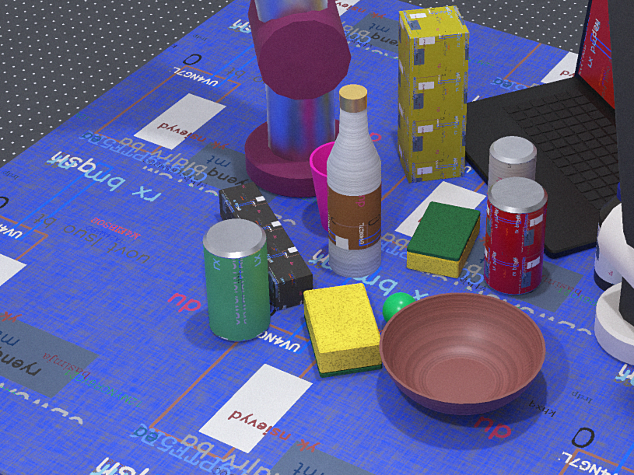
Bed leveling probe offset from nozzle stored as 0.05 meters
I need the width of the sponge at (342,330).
About 0.07 meters.
